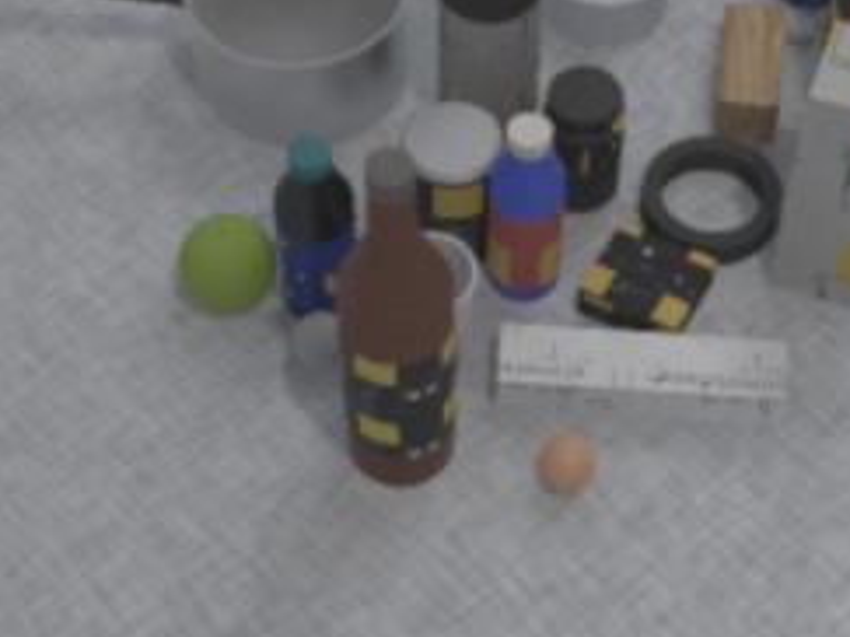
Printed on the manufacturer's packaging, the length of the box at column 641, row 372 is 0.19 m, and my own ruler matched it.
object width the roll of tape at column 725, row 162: 0.1 m.
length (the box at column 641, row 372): 0.19 m.
